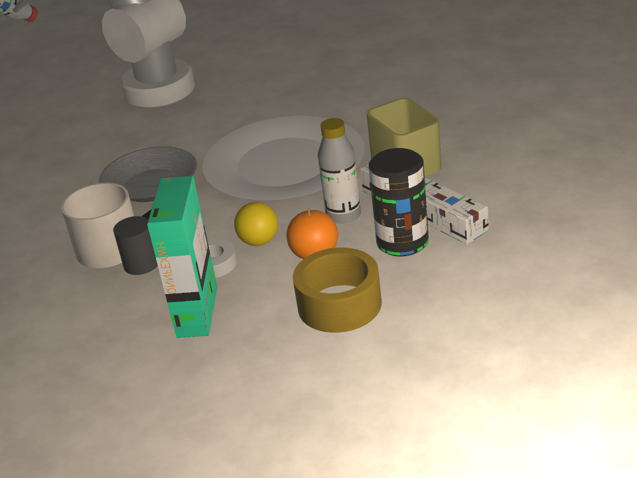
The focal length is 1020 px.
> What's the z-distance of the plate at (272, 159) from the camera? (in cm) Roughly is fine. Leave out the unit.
150
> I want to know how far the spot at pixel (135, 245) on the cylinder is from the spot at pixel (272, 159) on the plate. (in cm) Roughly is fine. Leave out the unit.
30
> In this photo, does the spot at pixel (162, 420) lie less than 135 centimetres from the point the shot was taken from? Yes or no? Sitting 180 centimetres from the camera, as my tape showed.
no
